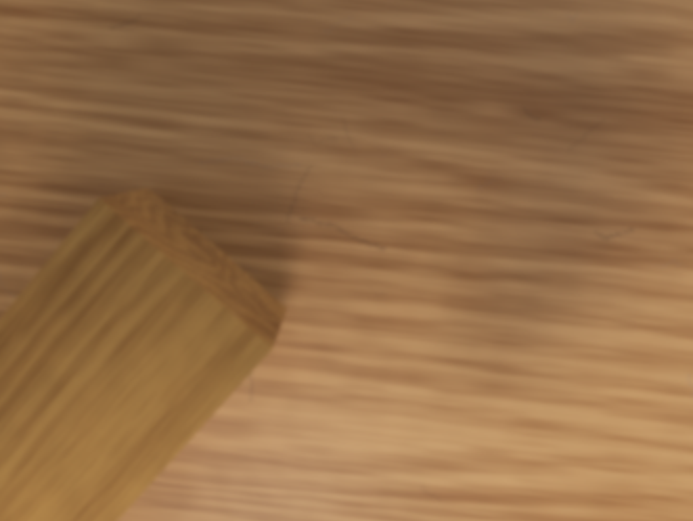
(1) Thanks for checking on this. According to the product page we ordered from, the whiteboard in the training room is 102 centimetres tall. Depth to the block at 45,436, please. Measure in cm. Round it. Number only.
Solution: 18
